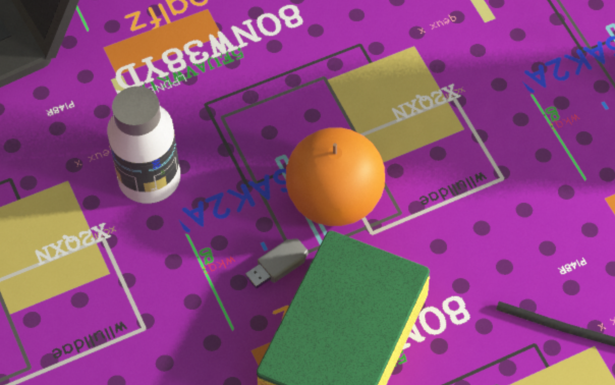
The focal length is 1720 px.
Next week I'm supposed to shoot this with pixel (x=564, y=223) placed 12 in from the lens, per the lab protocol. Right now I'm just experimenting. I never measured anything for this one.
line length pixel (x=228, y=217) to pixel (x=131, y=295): 3.3 in
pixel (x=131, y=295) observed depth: 45.2 in
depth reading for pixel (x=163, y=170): 45.4 in
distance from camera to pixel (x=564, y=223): 45.9 in
